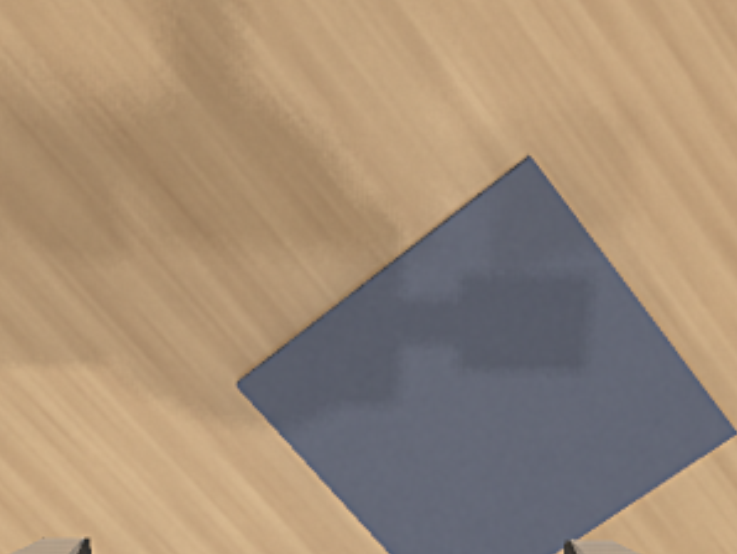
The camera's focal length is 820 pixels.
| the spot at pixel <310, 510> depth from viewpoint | 0.233 metres |
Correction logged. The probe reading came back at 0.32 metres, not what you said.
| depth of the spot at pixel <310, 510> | 0.32 metres |
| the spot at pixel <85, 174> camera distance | 0.28 metres |
